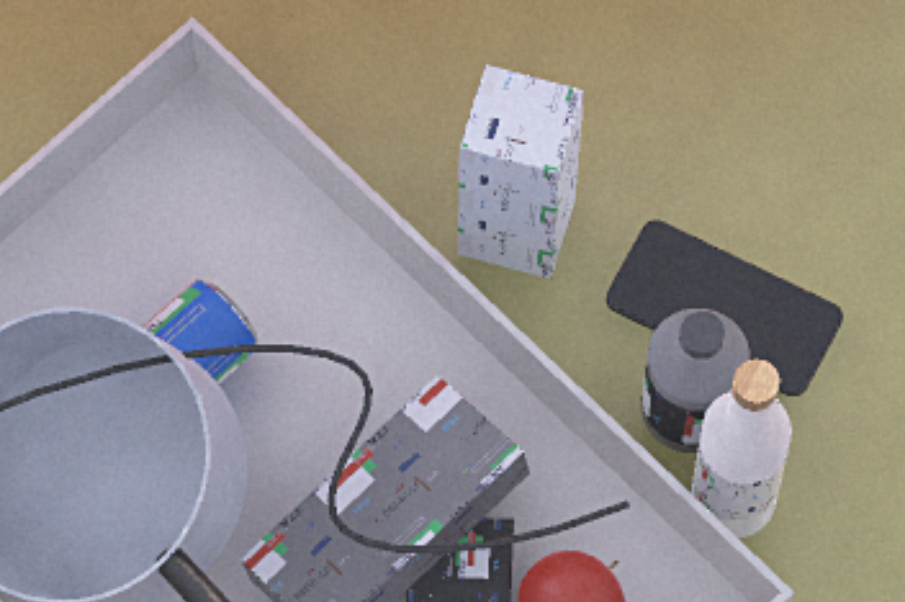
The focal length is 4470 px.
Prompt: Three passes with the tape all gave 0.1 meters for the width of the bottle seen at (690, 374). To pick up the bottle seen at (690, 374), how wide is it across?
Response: 0.1 meters

